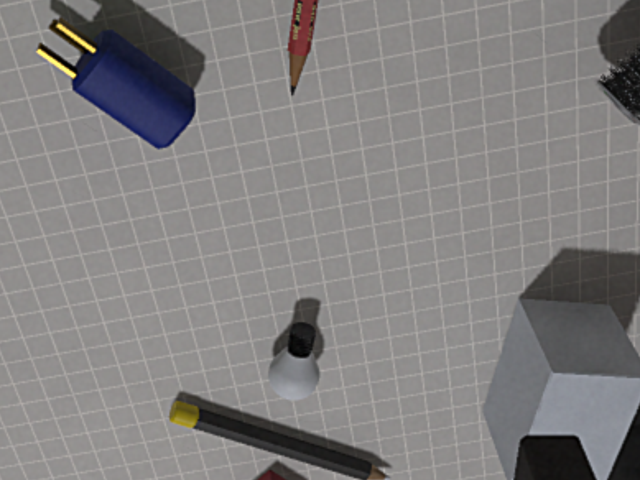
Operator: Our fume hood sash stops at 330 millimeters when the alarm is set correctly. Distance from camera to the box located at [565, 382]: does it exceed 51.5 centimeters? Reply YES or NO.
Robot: NO
